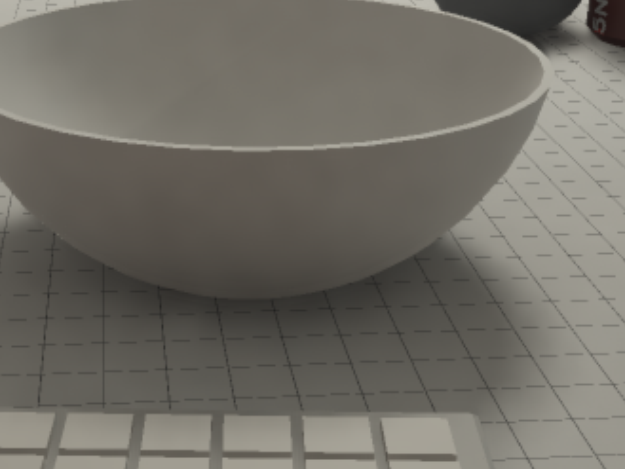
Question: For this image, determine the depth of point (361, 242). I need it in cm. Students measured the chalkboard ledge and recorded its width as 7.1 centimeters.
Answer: 36.5 centimeters

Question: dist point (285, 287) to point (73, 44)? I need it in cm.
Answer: 15.5 centimeters

